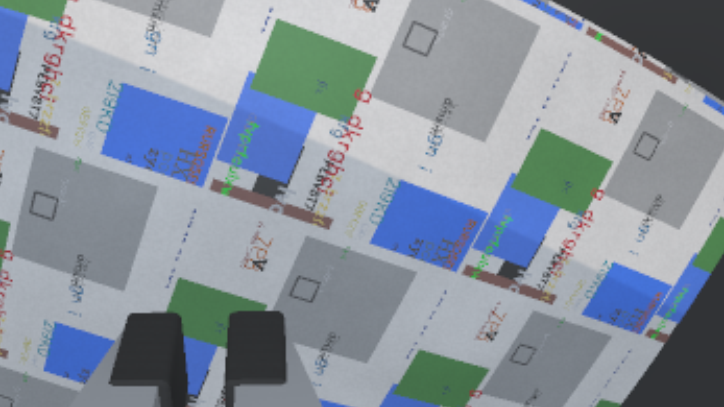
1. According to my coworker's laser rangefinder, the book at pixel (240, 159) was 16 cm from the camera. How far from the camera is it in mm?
160
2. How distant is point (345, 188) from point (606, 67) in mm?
72
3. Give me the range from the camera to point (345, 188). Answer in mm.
167
